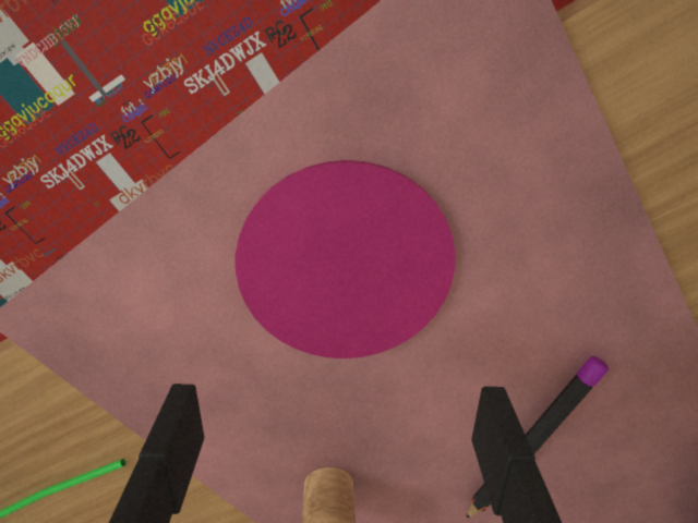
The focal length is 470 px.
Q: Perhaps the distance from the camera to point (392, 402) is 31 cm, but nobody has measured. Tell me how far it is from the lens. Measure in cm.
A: 25.4
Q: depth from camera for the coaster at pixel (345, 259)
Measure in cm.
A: 20.9
